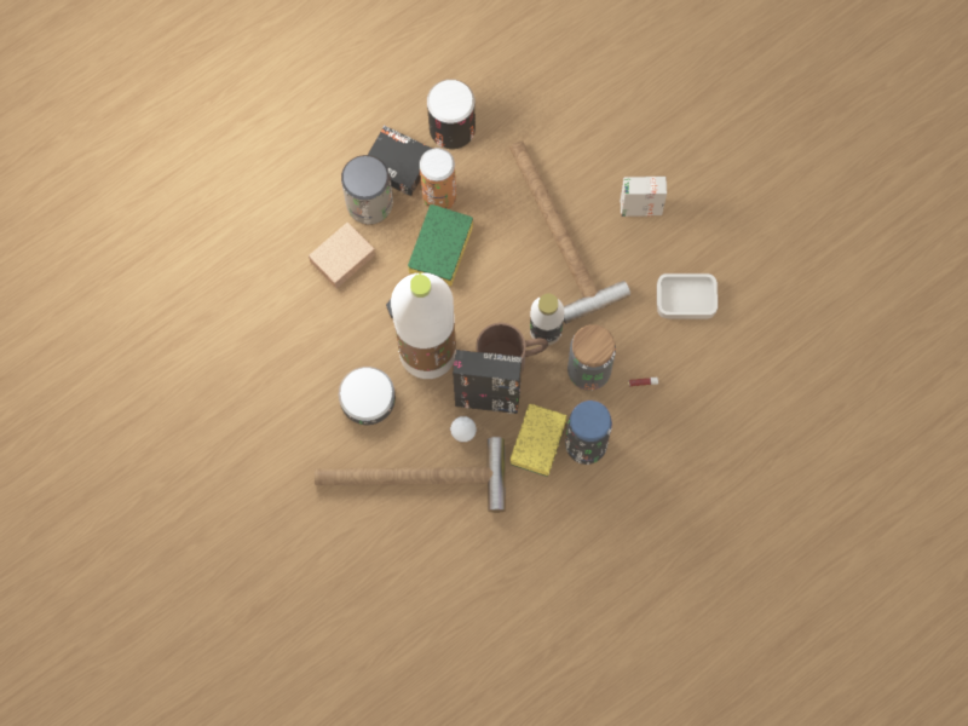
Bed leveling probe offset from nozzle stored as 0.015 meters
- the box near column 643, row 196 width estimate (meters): 0.07
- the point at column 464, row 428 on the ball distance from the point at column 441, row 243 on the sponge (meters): 0.3
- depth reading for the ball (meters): 2.77
